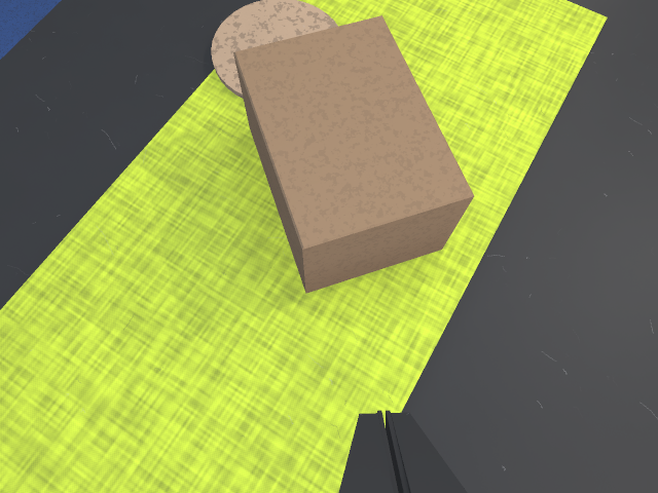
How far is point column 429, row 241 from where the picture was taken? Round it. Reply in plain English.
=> Point column 429, row 241 sits 26 cm from the camera.
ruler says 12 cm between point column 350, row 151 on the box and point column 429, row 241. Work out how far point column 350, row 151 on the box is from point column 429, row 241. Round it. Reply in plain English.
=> Measured point to point, point column 350, row 151 on the box and point column 429, row 241 are 12 cm apart.
